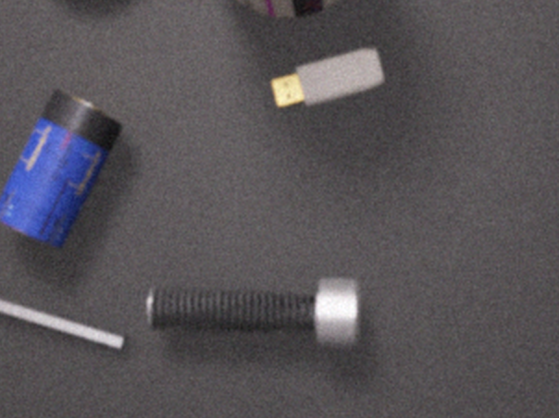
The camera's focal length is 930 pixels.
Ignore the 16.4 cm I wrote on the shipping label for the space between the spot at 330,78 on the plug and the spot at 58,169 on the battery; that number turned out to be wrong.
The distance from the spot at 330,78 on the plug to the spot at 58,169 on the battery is 12.5 cm.
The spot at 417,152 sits 42.2 cm from the camera.
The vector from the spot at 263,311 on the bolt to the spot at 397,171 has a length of 8.8 cm.
